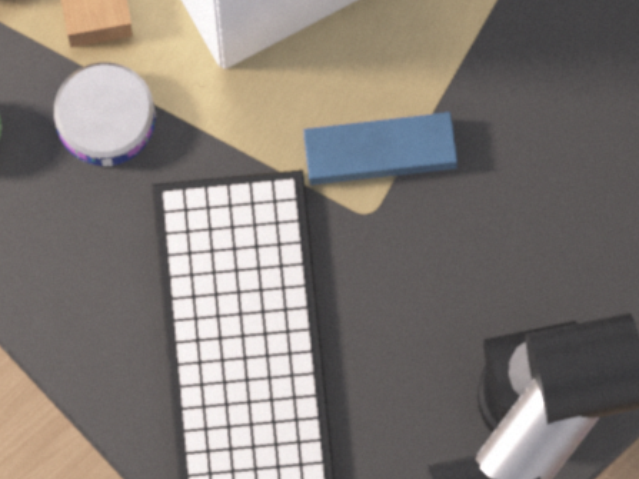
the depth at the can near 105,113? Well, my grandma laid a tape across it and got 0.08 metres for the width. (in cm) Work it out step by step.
Real size ≈ 8.0 cm (given)
Edges: (58, 125), (152, 102)
Apparent size = √((152 − 58)² + (125 − 102)²) = 97 px
Focal length ≈ 3850 px
Distance from the camera = focal length × real size ÷ apparent size = 3850 × 8.0 ÷ 97 = 317.5 cm
